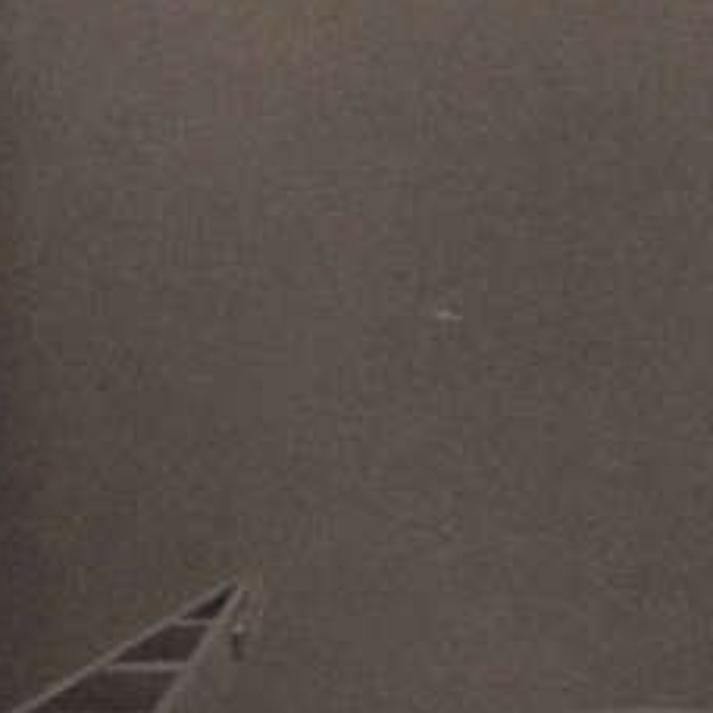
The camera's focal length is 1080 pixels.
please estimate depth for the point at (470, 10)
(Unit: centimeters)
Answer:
Maybe 25.1 cm.
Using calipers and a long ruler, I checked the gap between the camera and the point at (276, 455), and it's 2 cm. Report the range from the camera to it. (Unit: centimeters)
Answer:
I think there's been a mix-up: it looks like 28.6 cm, not 2 cm.
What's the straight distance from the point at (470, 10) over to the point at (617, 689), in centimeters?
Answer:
Close to 18.2 cm.
